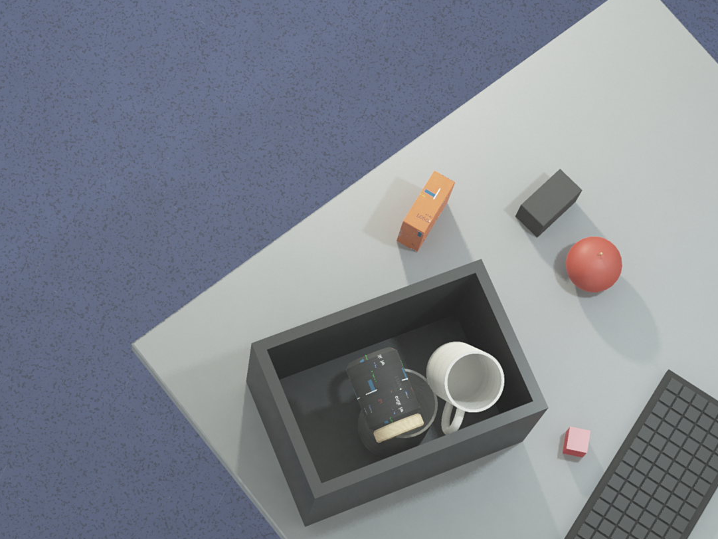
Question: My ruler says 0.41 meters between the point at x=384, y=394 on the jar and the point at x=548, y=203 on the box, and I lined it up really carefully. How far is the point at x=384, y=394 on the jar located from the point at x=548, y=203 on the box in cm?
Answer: 41 cm

